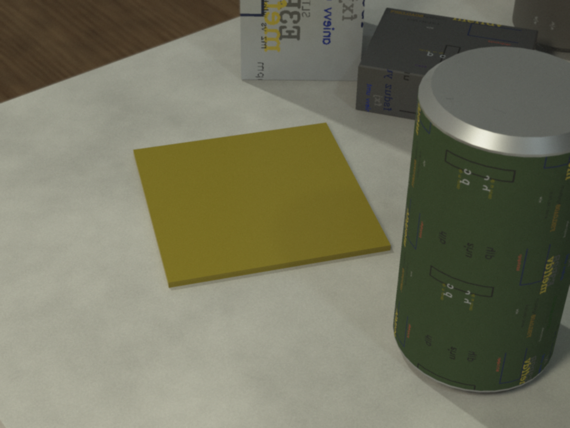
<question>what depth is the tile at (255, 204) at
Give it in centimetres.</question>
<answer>50.2 centimetres</answer>
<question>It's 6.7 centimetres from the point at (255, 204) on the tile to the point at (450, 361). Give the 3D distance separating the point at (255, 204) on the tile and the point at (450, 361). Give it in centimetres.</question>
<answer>6.7 centimetres</answer>
